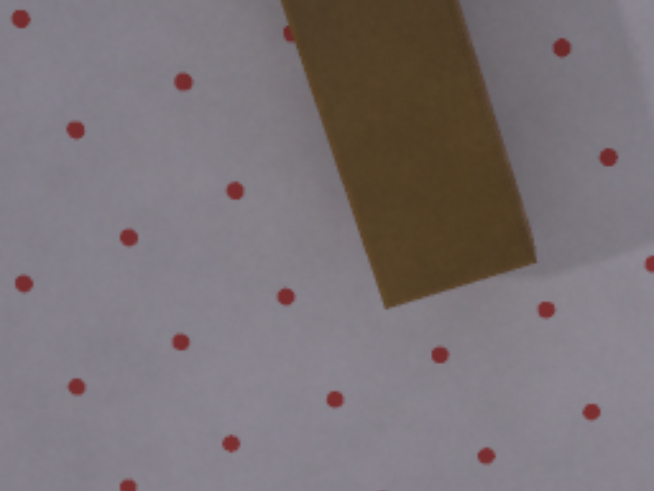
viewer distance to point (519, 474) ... 10.5 inches
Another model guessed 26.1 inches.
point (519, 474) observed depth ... 10.5 inches
